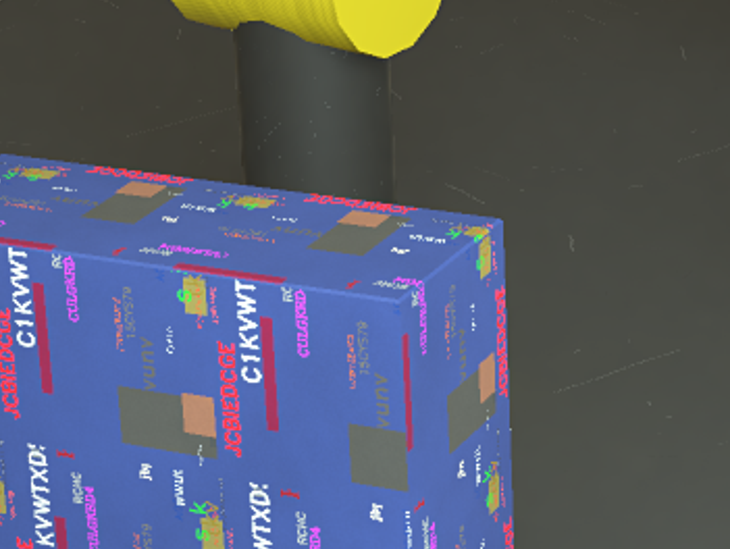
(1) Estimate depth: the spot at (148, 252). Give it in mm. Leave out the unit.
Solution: 882
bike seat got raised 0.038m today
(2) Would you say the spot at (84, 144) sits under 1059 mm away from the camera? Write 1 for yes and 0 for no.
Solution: 0
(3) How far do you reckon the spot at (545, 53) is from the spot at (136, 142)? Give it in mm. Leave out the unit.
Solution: 233
